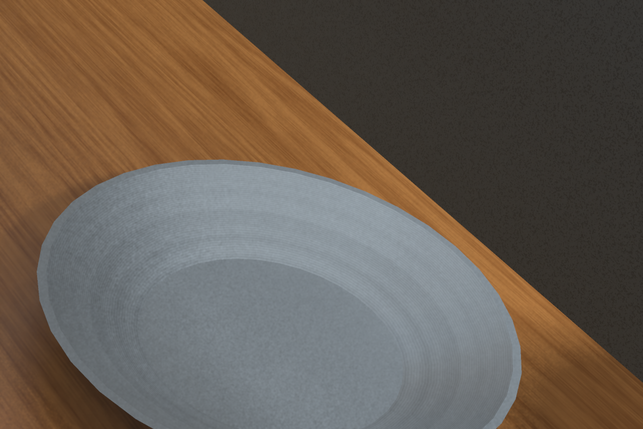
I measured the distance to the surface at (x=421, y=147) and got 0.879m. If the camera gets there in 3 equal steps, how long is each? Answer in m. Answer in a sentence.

That comes to 0.293m.

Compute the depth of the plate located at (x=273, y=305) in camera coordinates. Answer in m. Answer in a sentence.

The camera is 0.425m from the plate located at (x=273, y=305).

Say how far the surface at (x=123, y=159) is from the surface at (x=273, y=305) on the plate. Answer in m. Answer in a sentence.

I get 0.096m.

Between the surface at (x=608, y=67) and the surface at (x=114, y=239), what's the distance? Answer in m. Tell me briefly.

Straight line: 0.415m.

